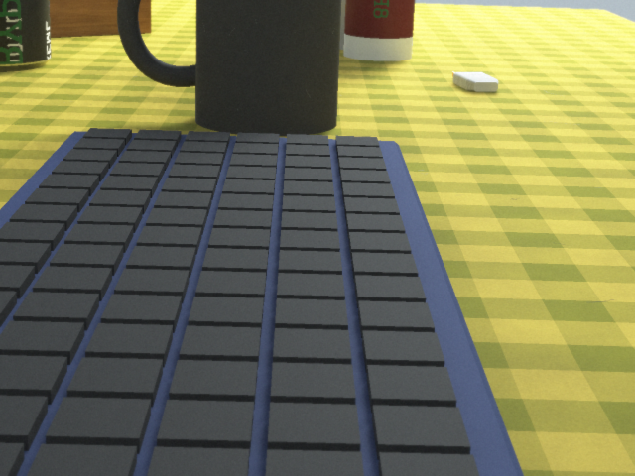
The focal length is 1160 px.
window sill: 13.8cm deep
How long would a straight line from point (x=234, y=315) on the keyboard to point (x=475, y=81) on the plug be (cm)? 43.4cm
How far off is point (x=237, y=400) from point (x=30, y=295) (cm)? 7.2cm
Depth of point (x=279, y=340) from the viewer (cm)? 24.5cm
